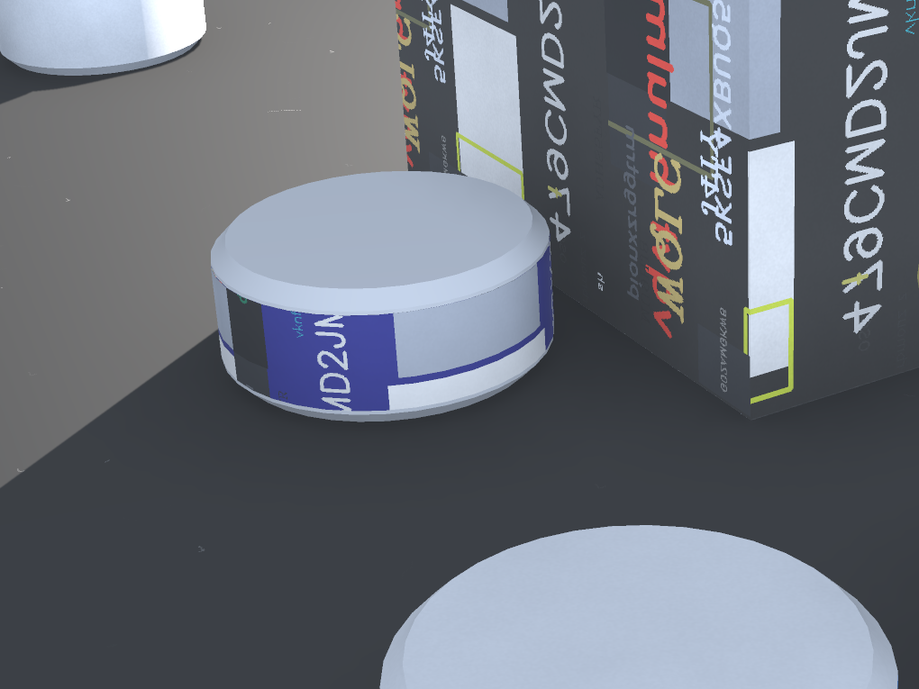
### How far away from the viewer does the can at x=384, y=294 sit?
about 18.5 in

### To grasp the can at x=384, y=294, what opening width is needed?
about 3.2 in

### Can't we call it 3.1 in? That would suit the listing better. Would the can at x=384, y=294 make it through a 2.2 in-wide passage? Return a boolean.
false

